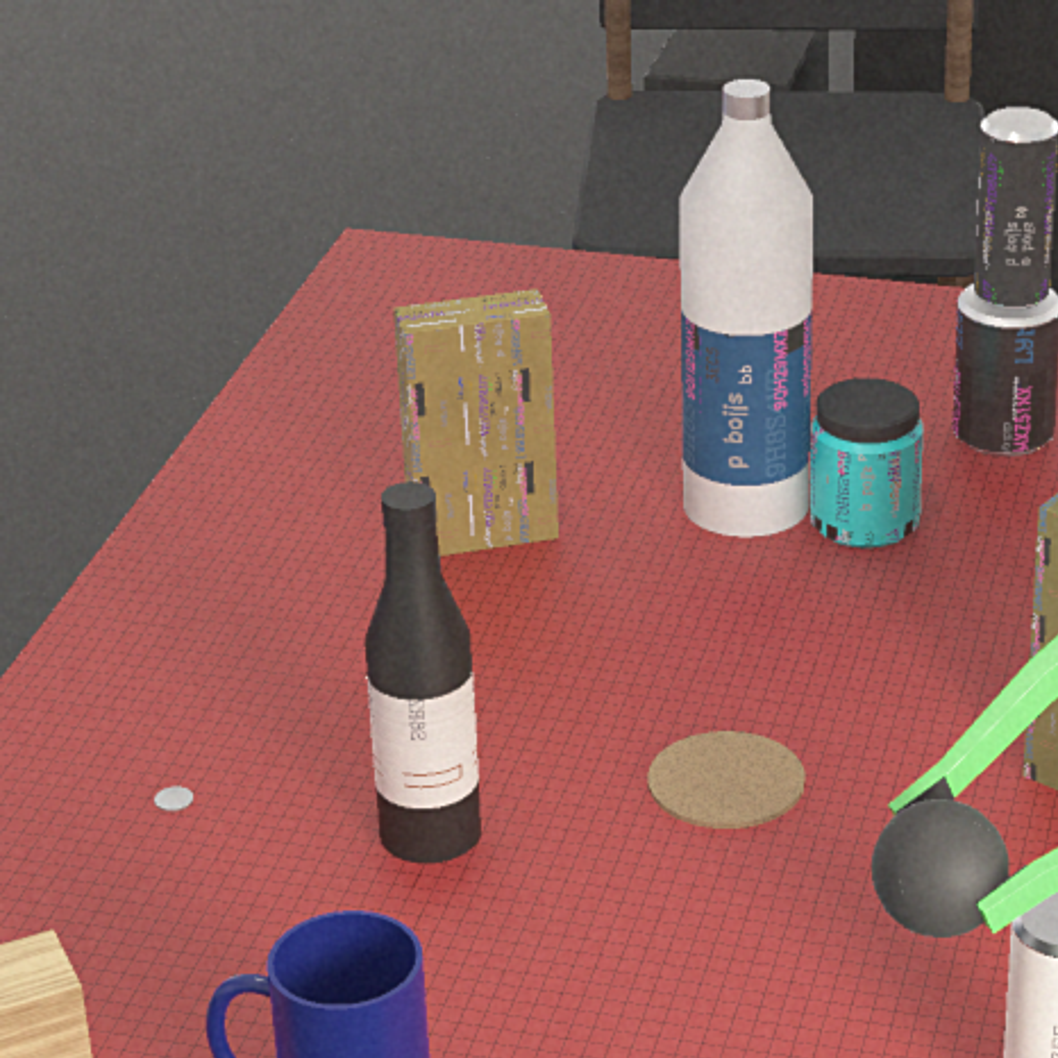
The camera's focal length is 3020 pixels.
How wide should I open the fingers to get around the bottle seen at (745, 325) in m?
Looks like 0.09 metres.
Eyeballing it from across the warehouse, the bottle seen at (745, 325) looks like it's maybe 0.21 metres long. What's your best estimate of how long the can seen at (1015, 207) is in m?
around 0.14 metres
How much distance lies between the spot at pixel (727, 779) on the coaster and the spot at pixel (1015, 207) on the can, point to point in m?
approx 0.49 metres
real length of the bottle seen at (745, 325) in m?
Estimated 0.32 metres.
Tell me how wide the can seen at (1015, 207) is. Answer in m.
Looks like 0.05 metres.
